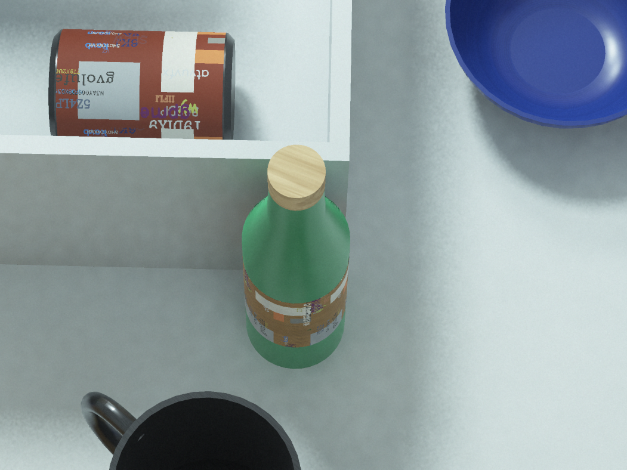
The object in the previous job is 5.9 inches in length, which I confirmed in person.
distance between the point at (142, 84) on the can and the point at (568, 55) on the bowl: 11 inches.
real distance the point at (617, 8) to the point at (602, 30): 0.7 inches.
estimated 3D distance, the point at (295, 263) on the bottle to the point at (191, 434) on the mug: 6.9 inches.
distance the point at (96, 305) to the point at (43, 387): 2.4 inches.
